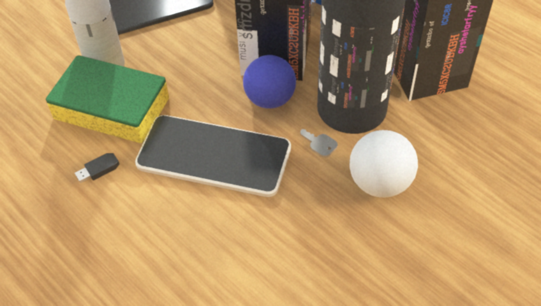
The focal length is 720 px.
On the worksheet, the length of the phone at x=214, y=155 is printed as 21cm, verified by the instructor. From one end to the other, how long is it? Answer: It's 21cm long.
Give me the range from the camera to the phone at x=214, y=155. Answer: That's 102.3cm.
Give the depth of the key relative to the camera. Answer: The depth is 104cm.
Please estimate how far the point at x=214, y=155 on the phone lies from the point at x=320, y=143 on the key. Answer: It comes to 15.4cm.
